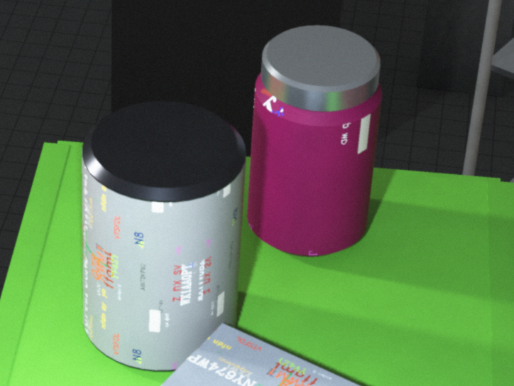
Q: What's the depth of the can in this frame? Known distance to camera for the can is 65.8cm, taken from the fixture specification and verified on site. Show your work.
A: Depth = 65.8 cm (your figure)
No estimate is needed, so the answer is 65.8 cm.
